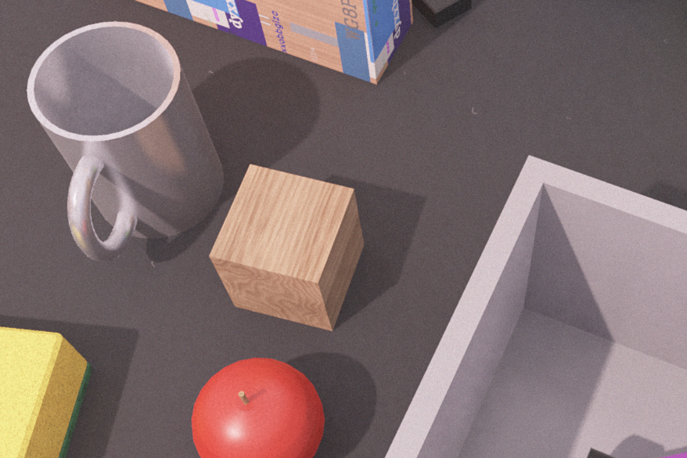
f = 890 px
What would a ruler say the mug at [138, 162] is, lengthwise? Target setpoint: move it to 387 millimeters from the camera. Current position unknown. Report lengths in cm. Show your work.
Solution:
Depth ~ 46.1 cm
Edges: (79, 29), (161, 237)
Apparent size = sqrt((161 - 79)**2 + (237 - 29)**2) = 224 px
Physical size = depth * apparent size / focal length = 46.1 * 224 / 890 = 11.6 cm
